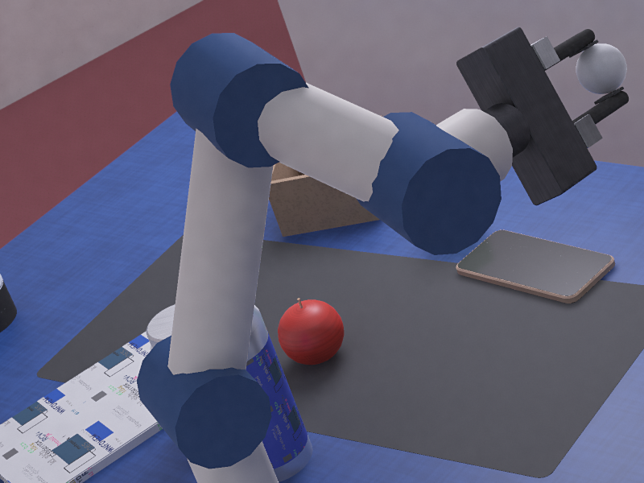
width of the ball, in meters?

roughly 0.04 m

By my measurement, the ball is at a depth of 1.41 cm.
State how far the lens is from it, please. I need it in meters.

About 1.41 m, going by the photo. Is 1.41 cm a typo?

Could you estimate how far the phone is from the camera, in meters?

roughly 1.71 m

